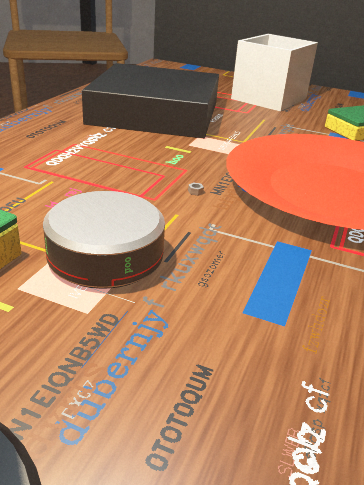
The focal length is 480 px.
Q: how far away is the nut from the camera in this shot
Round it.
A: Approximately 18 inches.
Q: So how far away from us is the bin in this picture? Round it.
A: Approximately 27 inches.
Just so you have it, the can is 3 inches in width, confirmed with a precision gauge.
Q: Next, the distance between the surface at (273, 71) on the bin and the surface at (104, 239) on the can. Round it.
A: Approximately 18 inches.
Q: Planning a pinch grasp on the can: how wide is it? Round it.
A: 3 inches.
